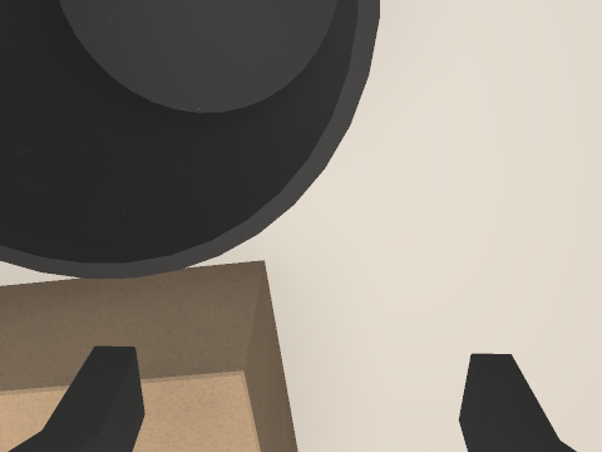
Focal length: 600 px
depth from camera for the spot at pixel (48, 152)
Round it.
Approx. 13 centimeters

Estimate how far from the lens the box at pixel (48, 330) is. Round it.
Approx. 19 centimeters

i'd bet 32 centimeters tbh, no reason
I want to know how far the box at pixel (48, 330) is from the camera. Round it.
Approx. 19 centimeters

